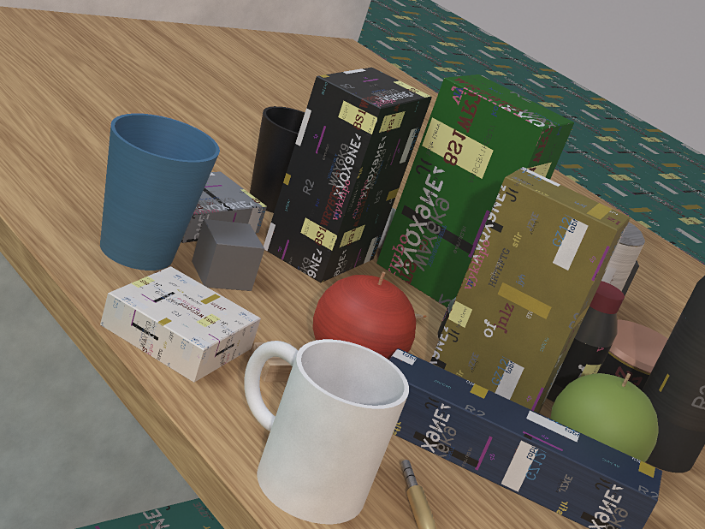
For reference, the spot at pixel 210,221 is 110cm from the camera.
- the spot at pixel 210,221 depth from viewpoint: 110cm
